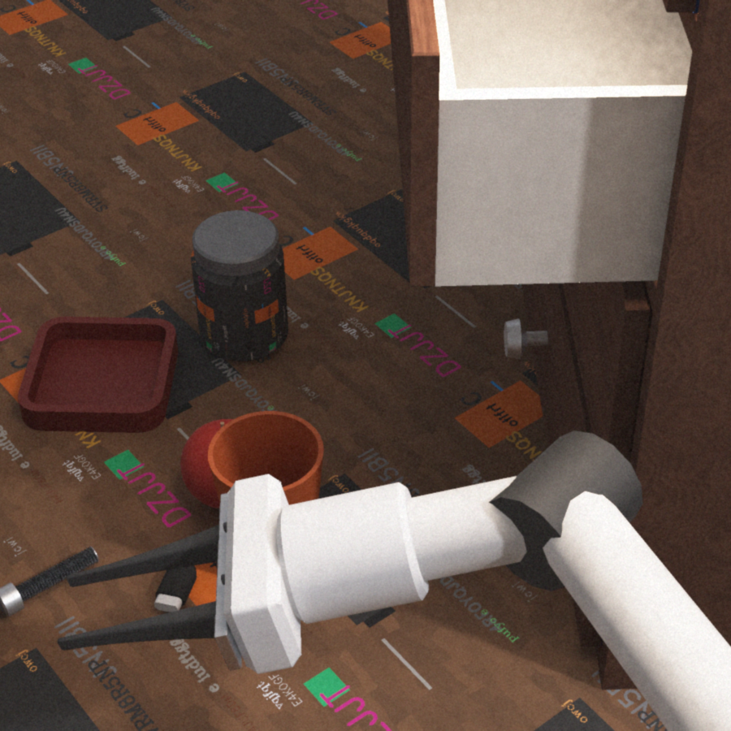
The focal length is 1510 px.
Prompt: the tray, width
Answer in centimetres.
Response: 10.6 cm

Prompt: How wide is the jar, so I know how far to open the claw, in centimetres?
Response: 6.5 cm

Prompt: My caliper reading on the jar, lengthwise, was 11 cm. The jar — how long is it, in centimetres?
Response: 11 cm

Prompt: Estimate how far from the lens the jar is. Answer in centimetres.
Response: 107.2 cm

